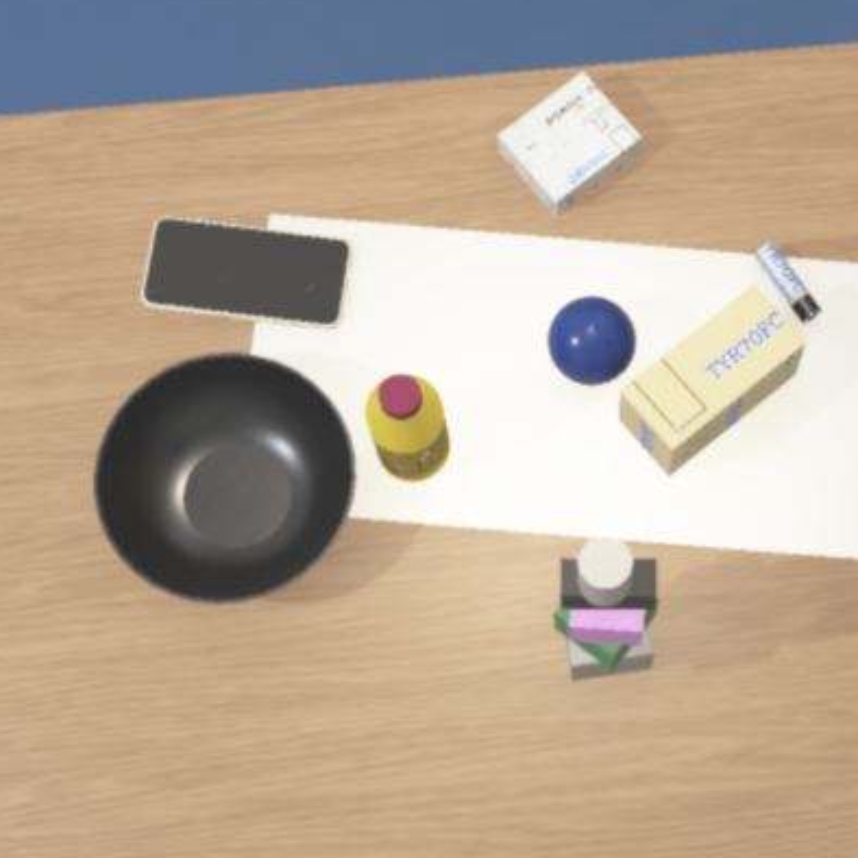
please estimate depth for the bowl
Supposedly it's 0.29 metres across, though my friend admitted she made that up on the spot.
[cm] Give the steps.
Physical size ≈ 18.5 cm
Edges: (94, 477), (356, 477)
Apparent size = 356 - 94 = 262 px
Focal length ≈ 2140 px
Depth = focal length × physical size / apparent size = 2140 × 18.5 / 262 = 151.1 cm
